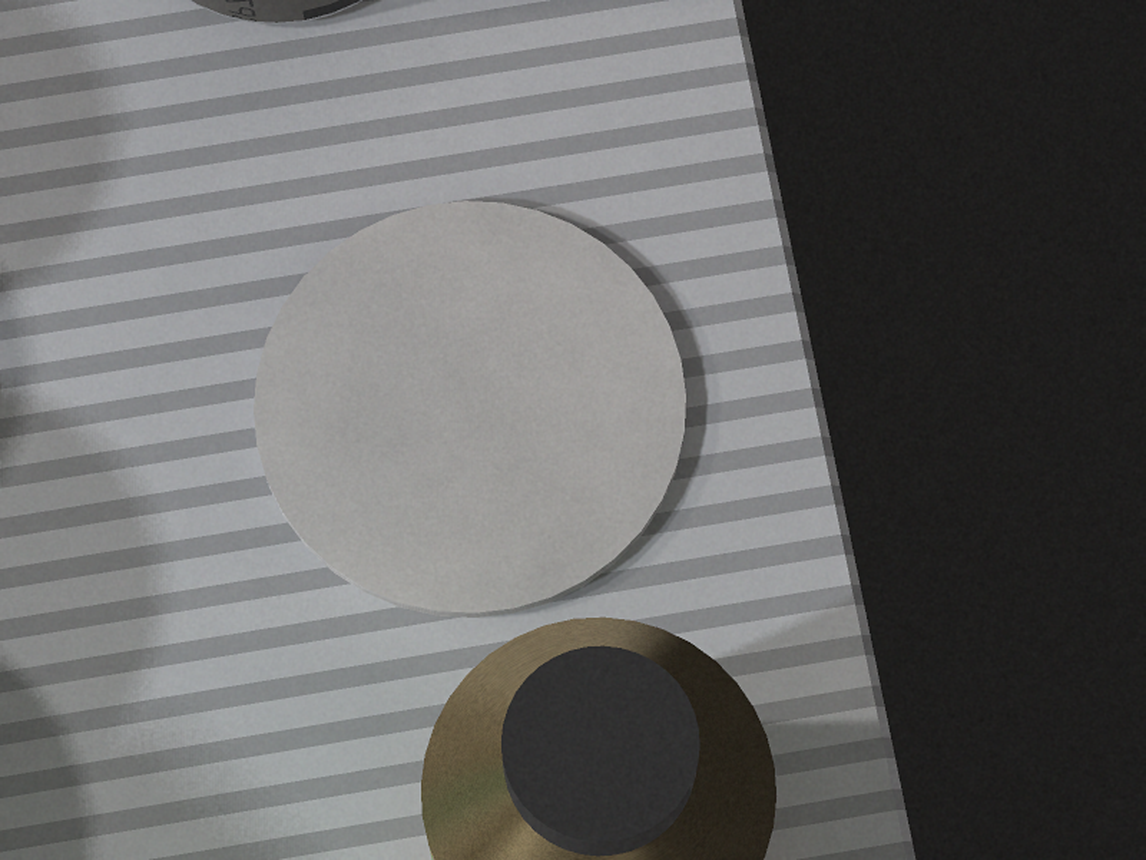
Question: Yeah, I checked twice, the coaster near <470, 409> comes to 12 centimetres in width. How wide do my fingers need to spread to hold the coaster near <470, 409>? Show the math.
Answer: True size = 12.0 cm, as given
So the width is 12.0 cm.
